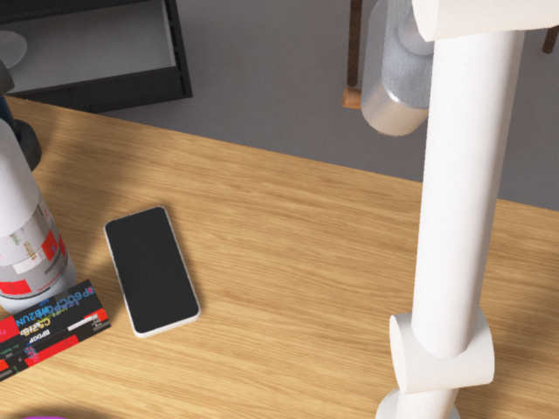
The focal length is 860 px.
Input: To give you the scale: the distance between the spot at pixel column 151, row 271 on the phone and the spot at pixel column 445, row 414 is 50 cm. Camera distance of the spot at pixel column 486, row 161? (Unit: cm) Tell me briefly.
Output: The depth is 68.7 cm.
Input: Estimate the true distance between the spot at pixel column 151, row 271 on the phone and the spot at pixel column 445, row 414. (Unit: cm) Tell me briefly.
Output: I get 50 cm.
